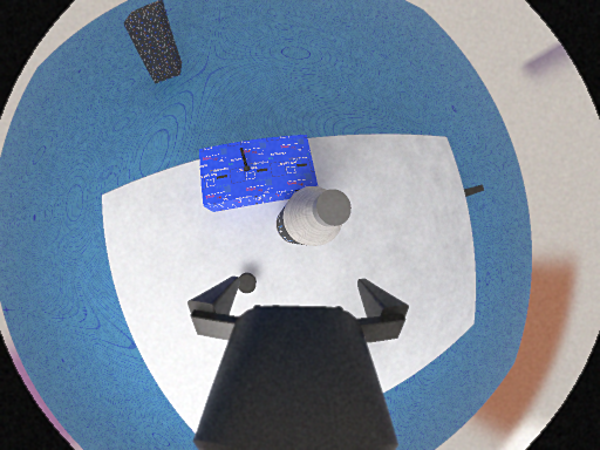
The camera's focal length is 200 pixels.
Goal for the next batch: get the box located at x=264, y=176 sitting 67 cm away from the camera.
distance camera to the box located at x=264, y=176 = 26.9 cm
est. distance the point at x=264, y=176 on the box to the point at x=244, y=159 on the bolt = 3.7 cm
